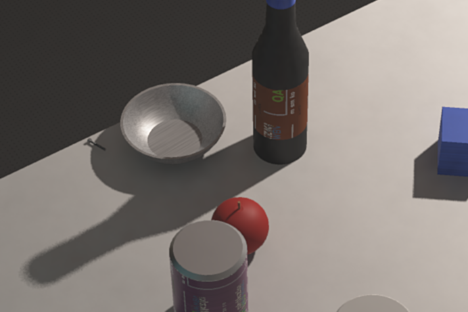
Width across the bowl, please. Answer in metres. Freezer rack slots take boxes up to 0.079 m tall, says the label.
Width-wise, the bowl comes in at 0.12 m.

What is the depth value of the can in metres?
The distance from the camera to the can is 1.32 m.

